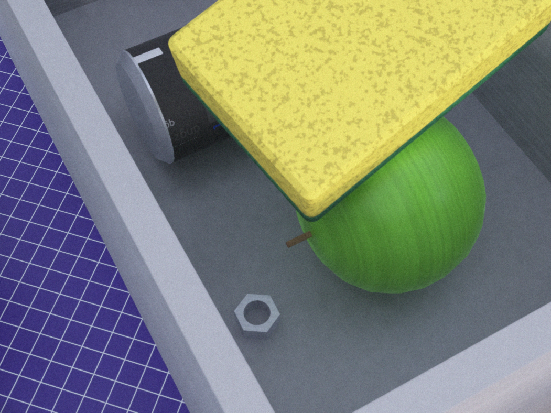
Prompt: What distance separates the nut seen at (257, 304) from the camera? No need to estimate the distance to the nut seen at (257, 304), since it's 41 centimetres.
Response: 41 centimetres

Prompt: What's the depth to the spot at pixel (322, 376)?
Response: 39.6 centimetres

